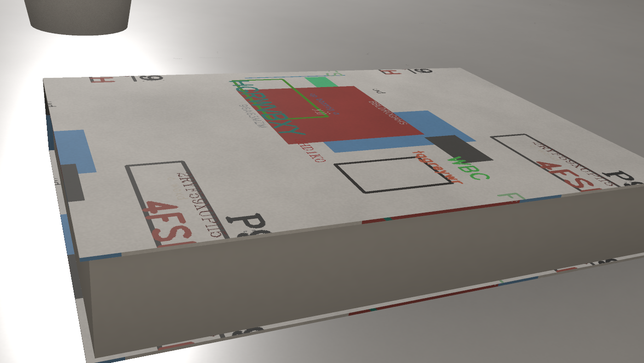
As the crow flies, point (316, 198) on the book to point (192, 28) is 13 inches.
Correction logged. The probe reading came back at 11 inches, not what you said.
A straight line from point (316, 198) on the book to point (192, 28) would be 11 inches long.
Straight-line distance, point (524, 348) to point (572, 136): 3 inches.
